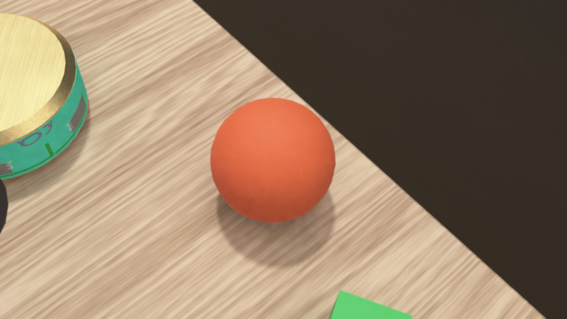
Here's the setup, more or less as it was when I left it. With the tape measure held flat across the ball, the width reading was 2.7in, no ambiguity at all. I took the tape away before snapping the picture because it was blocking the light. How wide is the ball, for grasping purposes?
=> 2.7in wide.
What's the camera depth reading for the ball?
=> It's 11.7in away.
